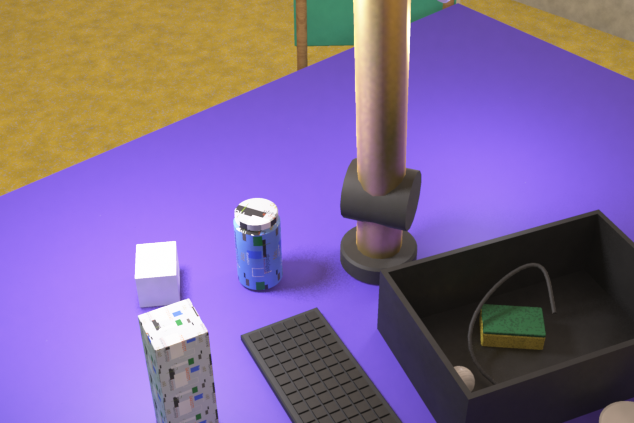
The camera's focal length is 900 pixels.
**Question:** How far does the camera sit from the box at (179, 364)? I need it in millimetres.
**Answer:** 1109

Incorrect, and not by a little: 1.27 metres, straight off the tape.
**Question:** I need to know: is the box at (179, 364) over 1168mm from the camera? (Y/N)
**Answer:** Y

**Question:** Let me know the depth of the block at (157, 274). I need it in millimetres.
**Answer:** 1589

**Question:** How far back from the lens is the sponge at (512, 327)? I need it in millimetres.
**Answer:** 1527

